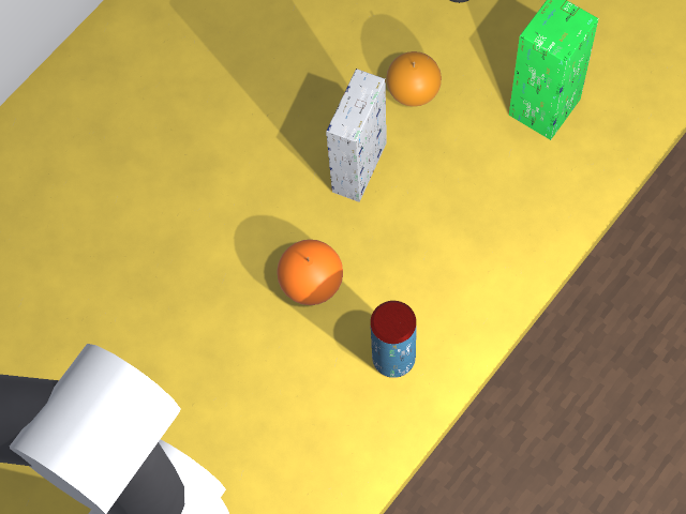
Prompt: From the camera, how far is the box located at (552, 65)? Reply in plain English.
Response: Looks like 6.1 ft.

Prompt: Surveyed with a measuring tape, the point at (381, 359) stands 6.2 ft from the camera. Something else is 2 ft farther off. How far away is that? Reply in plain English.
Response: Going by the figure you gave, it's 8.2 ft.

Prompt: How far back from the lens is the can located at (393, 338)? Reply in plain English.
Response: It's 6 ft away.

